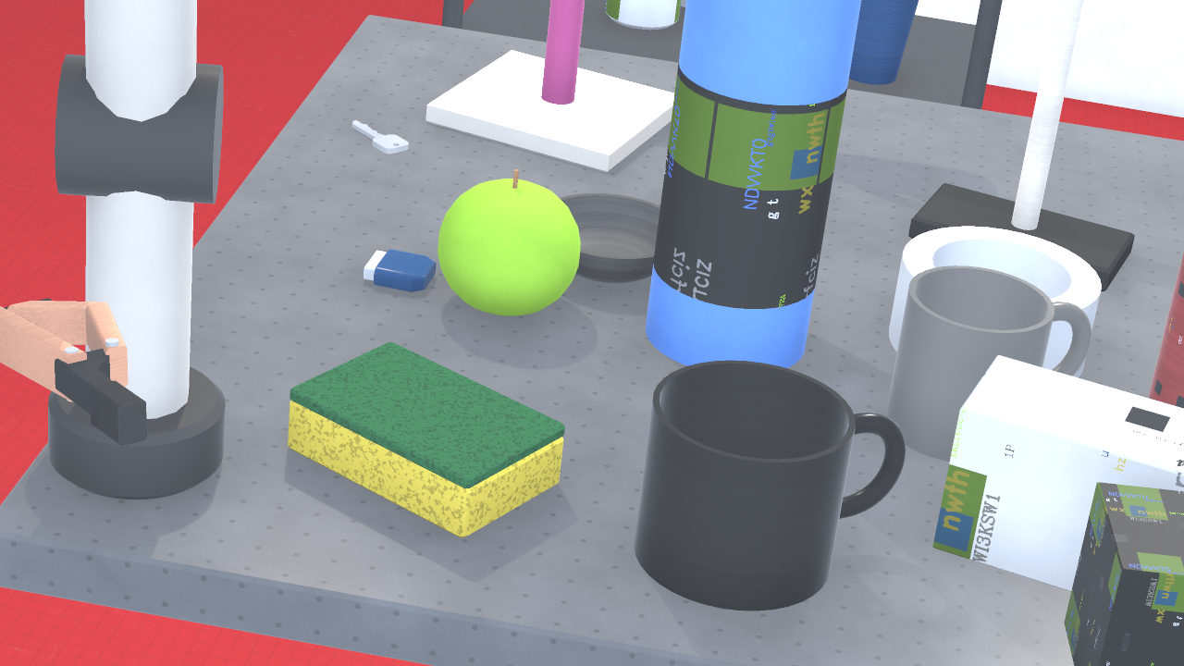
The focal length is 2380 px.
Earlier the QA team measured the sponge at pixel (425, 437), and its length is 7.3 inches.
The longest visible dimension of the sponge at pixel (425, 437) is 7.3 inches.
